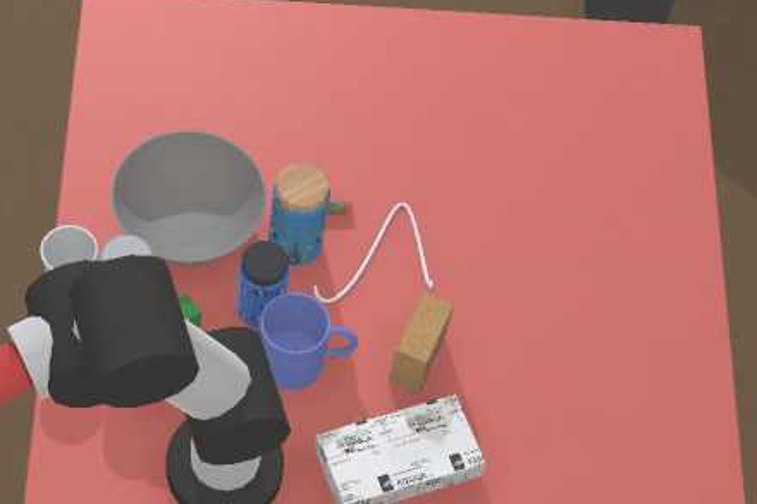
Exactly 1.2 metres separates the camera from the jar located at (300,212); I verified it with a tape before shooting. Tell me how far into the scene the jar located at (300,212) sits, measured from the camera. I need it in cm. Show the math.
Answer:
Depth: about 120.0 cm, as given
There's nothing to calculate: the depth is 120.0 cm.
